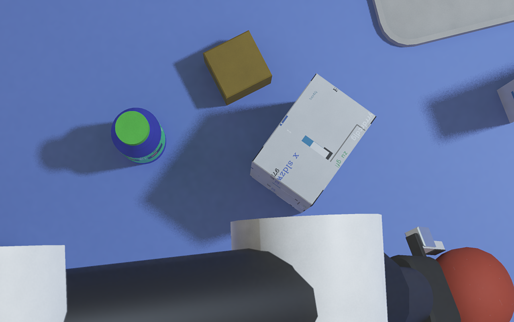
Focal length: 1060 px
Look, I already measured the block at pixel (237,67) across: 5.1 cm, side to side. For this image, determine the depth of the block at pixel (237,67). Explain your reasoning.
Actual span ≈ 5.1 cm, as given
Opposite edges: (213, 80), (261, 55)
Span in pixels = √((261 − 213)² + (80 − 55)²) = 54 px
Distance from the camera = focal length × actual span ÷ span in pixels = 1060 × 5.1 ÷ 54 = 100.1 cm
